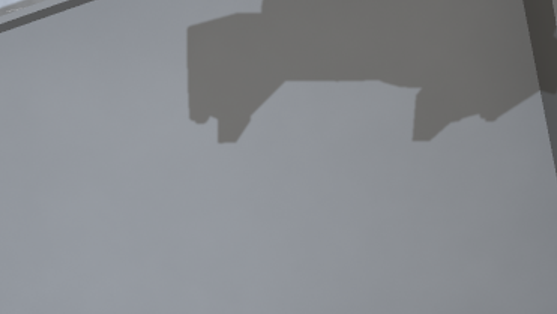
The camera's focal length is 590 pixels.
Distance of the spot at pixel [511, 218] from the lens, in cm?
28.1 cm
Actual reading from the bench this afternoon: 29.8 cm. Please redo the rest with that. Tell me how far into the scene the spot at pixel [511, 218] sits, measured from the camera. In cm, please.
29.8 cm
